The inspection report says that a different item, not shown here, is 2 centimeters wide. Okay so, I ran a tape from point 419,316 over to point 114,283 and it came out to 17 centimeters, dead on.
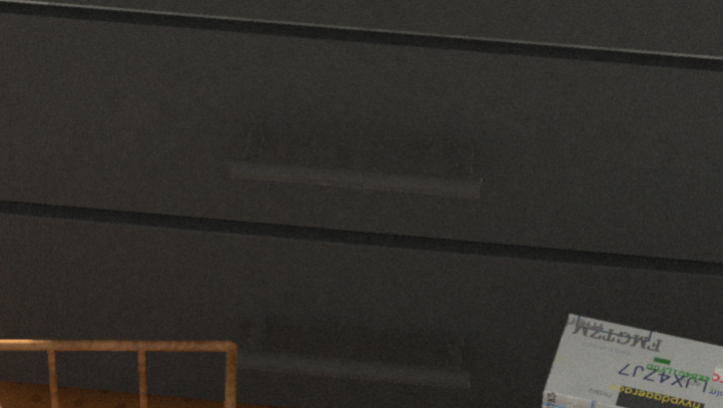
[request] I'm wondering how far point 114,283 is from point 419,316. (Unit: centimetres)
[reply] 17 centimeters
